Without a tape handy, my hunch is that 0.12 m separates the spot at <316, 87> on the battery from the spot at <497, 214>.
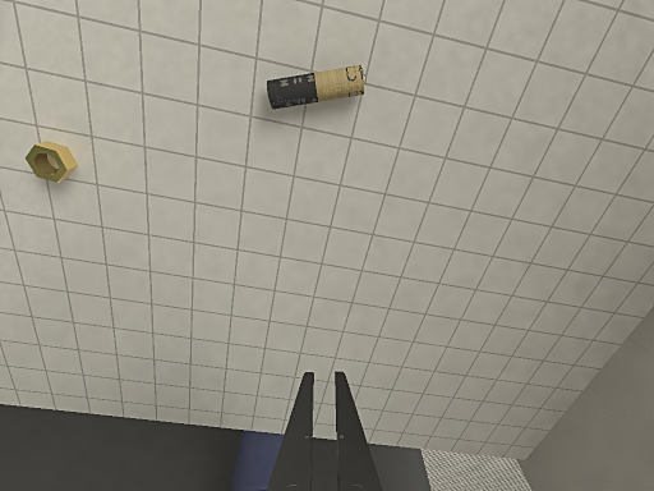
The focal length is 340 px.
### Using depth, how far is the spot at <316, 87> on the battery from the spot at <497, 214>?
0.143 m.

